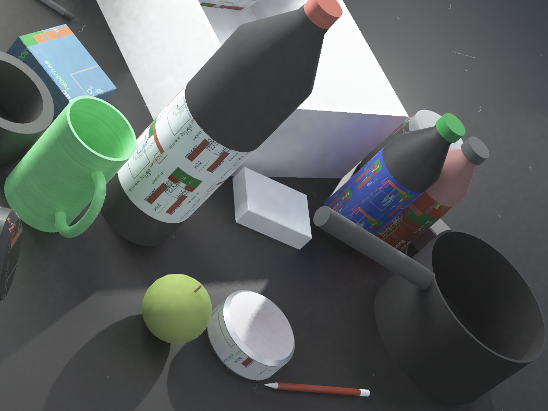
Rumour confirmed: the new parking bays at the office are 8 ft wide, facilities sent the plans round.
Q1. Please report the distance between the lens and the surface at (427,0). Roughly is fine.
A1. 7 ft

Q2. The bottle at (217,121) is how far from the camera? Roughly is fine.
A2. 4 ft

